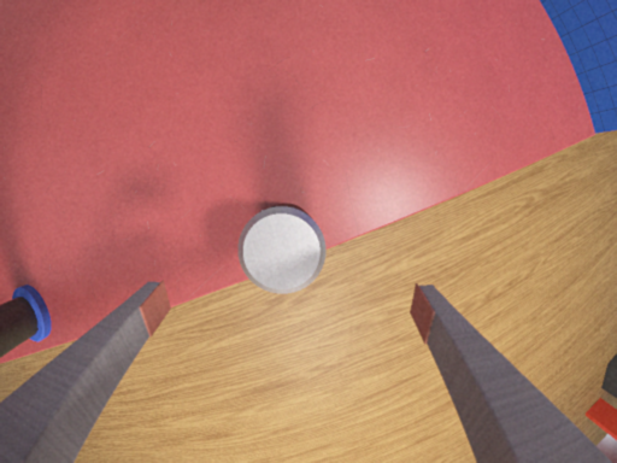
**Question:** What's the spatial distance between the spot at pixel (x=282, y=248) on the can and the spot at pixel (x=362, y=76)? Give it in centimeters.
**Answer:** 23 cm

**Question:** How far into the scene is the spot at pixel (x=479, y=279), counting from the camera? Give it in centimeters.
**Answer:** 107.2 cm

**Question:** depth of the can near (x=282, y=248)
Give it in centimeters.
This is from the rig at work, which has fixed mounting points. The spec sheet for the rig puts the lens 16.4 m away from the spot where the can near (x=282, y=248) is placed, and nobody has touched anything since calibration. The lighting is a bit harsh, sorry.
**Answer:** That 16.4 m doesn't fit this picture. I'd estimate 16.4 cm.

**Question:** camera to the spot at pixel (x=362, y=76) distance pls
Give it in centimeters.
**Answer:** 28.2 cm

